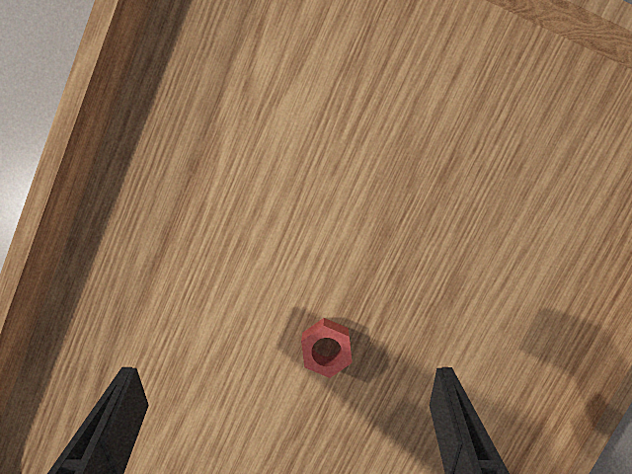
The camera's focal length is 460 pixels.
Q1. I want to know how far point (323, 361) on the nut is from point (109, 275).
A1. Around 9.6 cm, point to point.

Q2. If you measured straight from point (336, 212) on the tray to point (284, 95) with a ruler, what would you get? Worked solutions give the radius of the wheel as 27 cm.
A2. Roughly 5 cm in a straight line.

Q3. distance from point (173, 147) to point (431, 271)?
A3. That's roughly 11.5 cm.

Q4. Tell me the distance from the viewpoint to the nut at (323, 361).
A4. The depth is 18.8 cm.

